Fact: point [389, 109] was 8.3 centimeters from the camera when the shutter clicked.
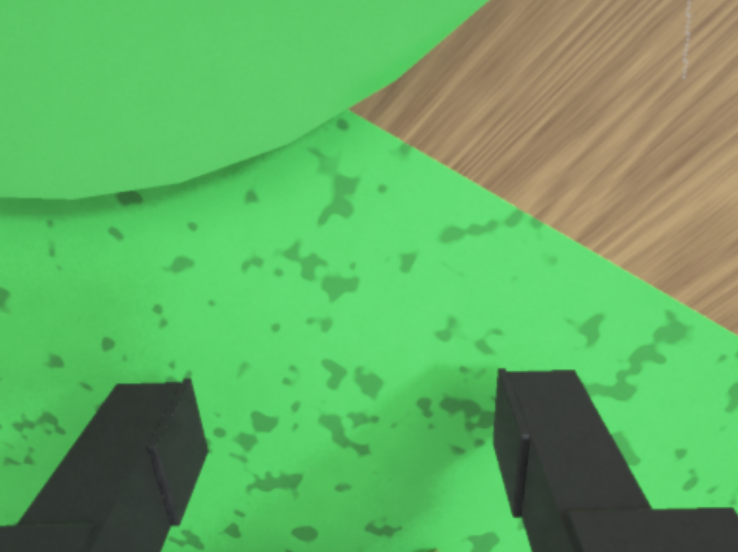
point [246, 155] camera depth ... 7.3 centimeters
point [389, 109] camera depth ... 8.3 centimeters
